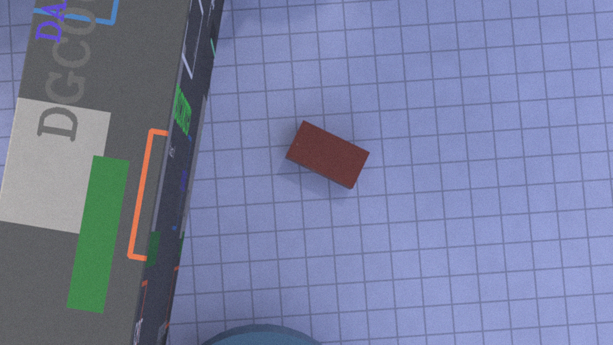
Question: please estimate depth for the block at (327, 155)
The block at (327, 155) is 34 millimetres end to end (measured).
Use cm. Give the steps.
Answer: True size ≈ 3.4 cm (as stated)
Opposite edges: (294, 139), (360, 171)
Size in the image = √((360 - 294)² + (171 - 139)²) = 73 px
Focal length ≈ 1080 px
Depth = focal length × true size / size in the image = 1080 × 3.4 / 73 = 50.3 cm
